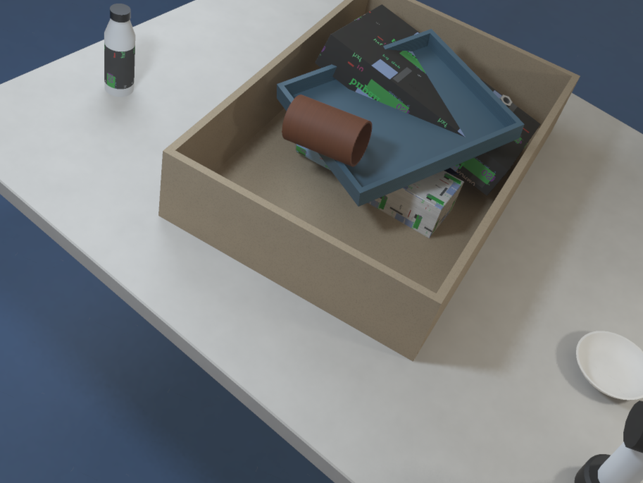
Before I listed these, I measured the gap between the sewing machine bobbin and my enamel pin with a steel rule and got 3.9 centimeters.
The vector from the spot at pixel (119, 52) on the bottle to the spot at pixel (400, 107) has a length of 43 centimeters.
